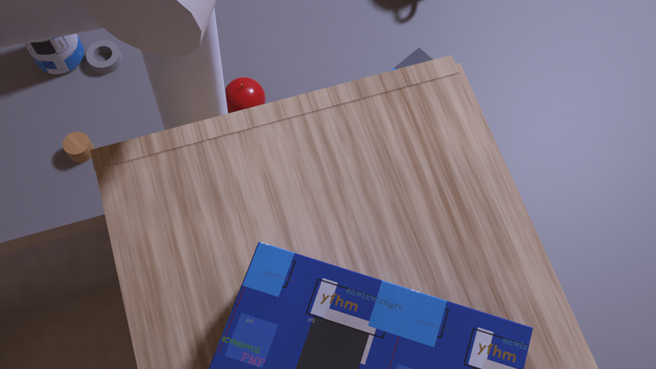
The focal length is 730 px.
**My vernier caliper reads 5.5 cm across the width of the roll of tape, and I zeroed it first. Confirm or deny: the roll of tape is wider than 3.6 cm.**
Yes

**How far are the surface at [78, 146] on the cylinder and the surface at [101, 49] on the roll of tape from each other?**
It comes to 19.9 cm.

